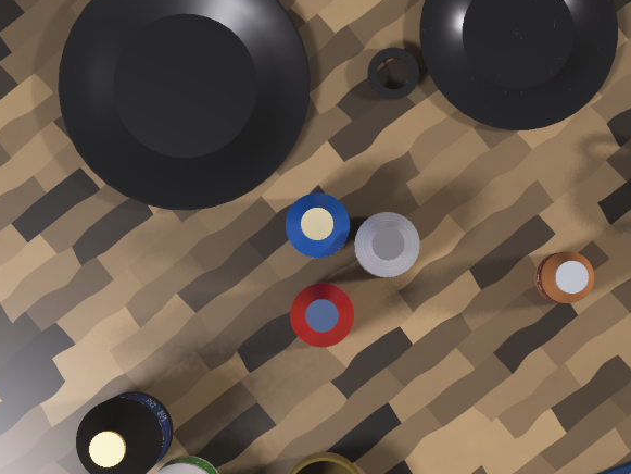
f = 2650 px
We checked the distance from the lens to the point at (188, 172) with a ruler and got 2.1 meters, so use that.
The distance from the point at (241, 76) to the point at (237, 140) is 0.05 meters.
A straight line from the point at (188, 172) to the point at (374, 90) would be 0.16 meters long.
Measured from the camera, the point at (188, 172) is 2.1 meters away.
